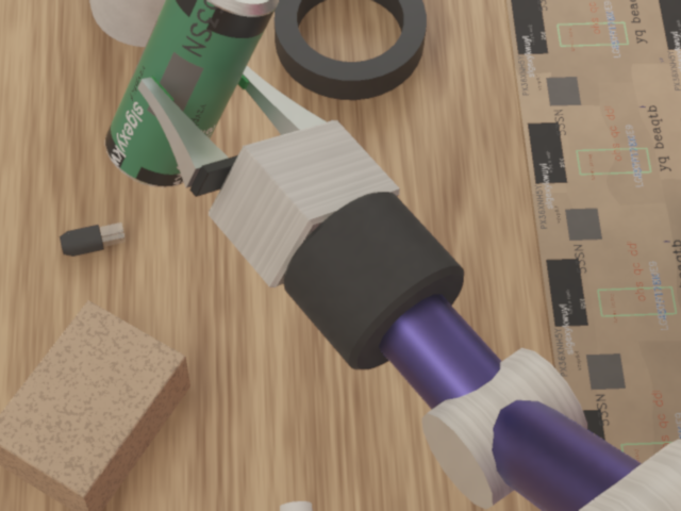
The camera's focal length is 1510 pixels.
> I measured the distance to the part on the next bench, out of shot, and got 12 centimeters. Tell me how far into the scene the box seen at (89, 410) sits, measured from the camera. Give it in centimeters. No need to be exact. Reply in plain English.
The box seen at (89, 410) is at a depth of 90 centimeters.
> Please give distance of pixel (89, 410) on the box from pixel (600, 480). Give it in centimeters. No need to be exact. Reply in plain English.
The vector from pixel (89, 410) on the box to pixel (600, 480) has a length of 37 centimeters.
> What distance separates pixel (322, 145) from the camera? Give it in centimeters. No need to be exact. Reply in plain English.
Pixel (322, 145) has a depth from the camera of 78 centimeters.
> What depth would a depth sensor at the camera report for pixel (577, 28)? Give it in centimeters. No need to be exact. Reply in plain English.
The depth at pixel (577, 28) is 194 centimeters.
